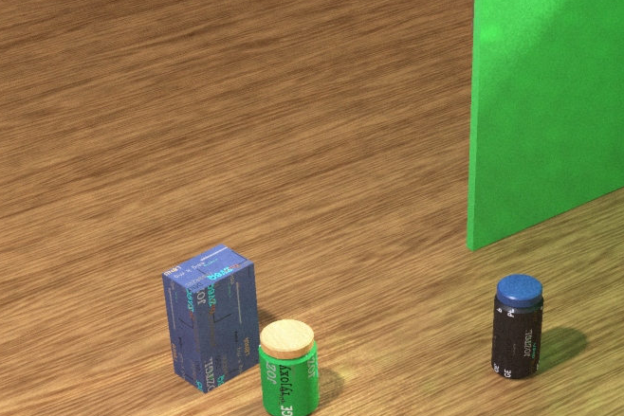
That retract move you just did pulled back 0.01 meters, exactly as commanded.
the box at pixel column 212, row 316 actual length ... 0.17 meters.
